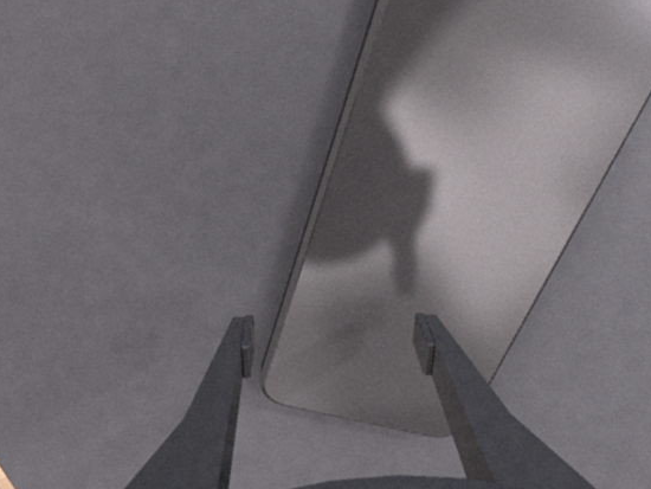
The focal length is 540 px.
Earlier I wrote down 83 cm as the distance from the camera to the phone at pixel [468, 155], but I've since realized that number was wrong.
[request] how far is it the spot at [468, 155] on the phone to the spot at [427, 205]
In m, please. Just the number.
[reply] 0.016
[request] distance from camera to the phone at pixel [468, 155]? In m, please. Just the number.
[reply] 0.141
